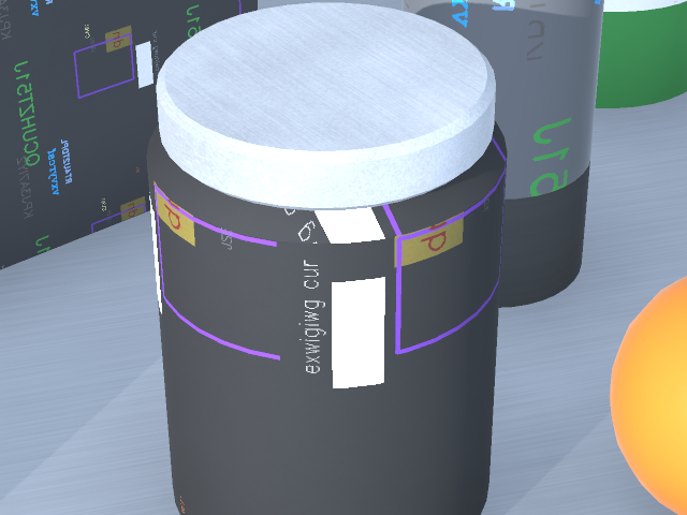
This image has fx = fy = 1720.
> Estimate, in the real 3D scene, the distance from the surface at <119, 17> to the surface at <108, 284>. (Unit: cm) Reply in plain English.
8.5 cm or so.
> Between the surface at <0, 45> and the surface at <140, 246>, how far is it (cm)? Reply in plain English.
Looks like 8.6 cm.
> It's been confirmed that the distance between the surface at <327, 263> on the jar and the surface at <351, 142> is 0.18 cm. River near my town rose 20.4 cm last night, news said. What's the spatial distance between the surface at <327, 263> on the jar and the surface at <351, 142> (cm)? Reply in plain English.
About 2.7 cm, going by the photo. Is 0.18 cm a typo?
